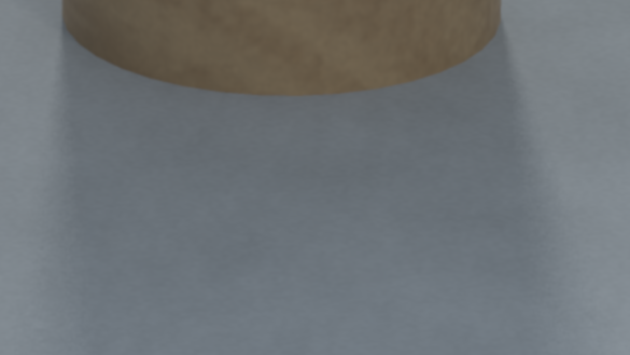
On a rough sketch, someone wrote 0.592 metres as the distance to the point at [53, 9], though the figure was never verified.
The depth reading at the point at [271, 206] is 0.51 metres.
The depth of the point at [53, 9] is 0.558 metres.
